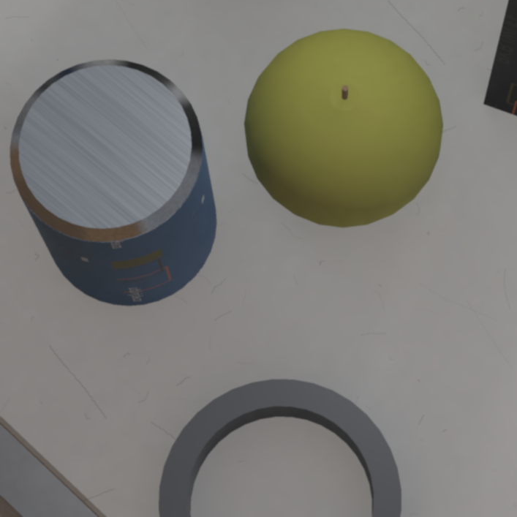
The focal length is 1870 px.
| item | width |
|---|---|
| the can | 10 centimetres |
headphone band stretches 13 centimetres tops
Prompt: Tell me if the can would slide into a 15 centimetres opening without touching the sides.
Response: yep

